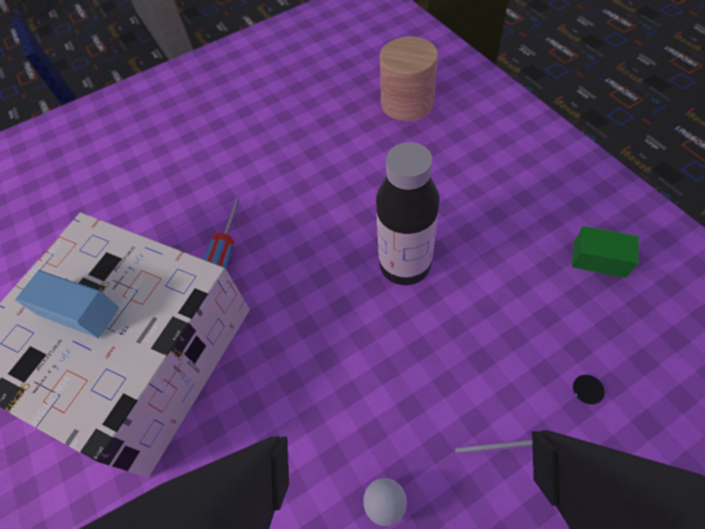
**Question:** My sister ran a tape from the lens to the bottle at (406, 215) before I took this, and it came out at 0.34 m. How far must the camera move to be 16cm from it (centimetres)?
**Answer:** 18

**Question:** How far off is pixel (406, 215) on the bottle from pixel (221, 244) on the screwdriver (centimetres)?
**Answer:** 18.5

